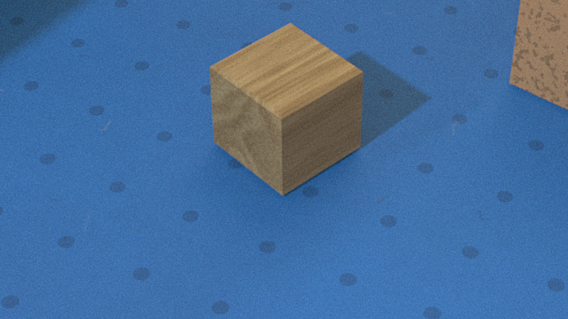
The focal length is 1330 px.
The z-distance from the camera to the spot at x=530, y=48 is 33.5 centimetres.
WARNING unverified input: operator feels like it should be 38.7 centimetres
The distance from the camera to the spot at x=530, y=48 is 33.5 centimetres.
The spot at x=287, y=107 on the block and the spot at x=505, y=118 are 6.6 centimetres apart.
